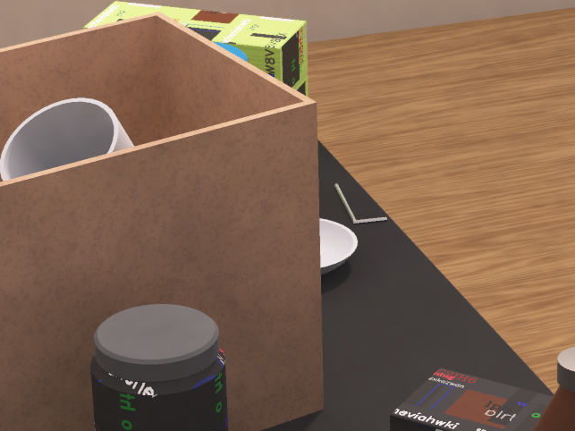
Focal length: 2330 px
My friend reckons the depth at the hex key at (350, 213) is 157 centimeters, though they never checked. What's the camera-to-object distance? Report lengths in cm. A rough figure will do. ~181 centimeters
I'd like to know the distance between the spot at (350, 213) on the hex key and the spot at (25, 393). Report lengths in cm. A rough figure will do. ~47 centimeters
